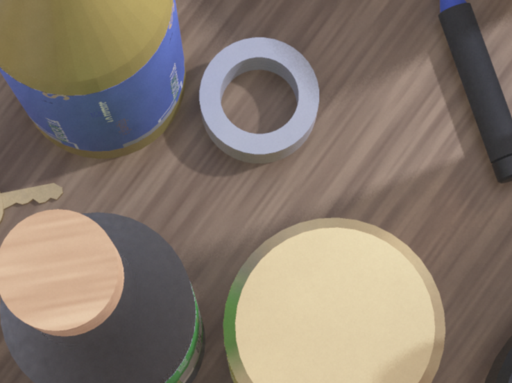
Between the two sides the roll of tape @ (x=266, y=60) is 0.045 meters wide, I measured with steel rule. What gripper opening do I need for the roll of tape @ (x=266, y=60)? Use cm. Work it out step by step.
Physical size = 4.5 cm (your figure)
So the width is 4.5 cm.
